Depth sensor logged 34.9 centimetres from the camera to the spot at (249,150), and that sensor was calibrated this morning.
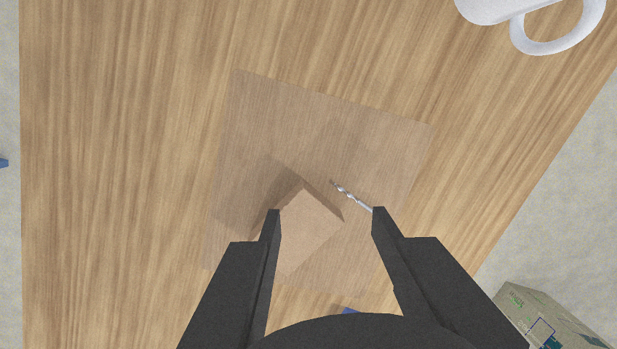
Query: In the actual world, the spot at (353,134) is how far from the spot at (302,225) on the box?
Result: 15.1 centimetres
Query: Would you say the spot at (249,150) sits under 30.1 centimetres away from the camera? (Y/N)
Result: N
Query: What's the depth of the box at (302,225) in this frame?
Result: 34.5 centimetres
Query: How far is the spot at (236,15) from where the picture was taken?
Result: 29.6 centimetres
